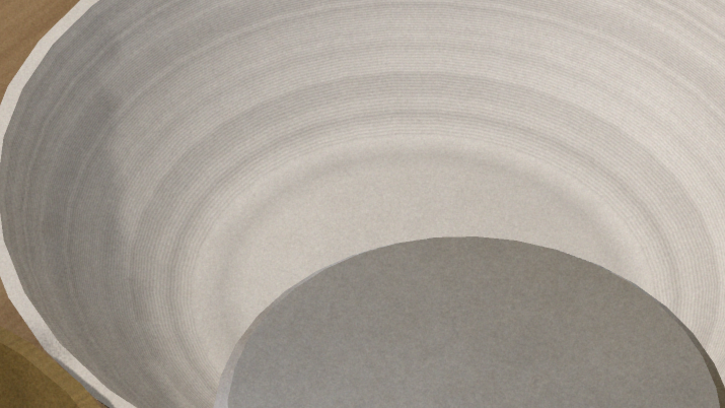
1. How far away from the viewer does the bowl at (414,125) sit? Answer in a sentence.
The bowl at (414,125) sits about 53.3 centimetres away.
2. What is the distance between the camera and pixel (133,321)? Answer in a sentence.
Pixel (133,321) sits about 48.1 centimetres away.
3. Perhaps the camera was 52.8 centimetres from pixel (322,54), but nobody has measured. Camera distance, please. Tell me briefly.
About 53.4 centimetres from the camera.
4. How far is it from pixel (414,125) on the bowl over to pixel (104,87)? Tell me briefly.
approx 6.8 centimetres
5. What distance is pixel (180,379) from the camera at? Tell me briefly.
Close to 47.4 centimetres.
